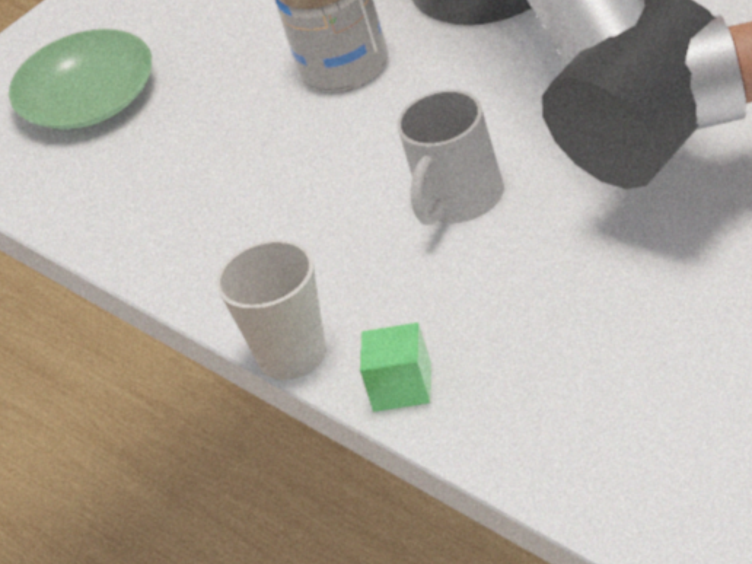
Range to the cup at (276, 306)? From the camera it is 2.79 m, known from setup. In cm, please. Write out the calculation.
Depth = 279.0 cm, as given
No estimate is needed, so the answer is 279.0 cm.
